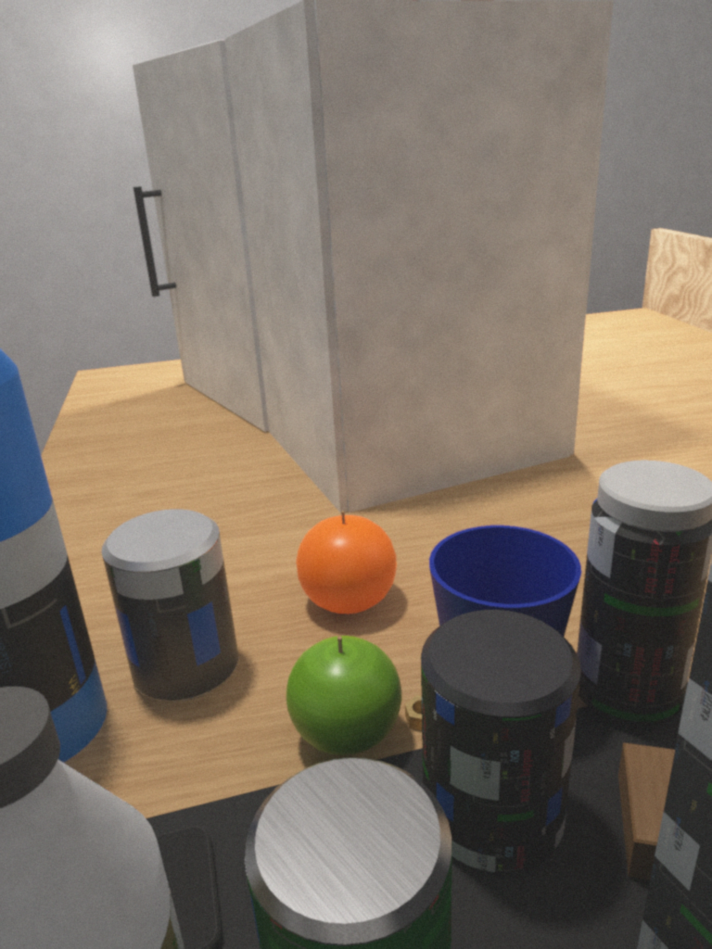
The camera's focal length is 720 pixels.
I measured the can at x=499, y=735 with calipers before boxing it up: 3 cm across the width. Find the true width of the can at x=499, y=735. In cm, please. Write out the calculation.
Real span ≈ 3.0 cm (given)
There's nothing to calculate: the width is 3.0 cm.
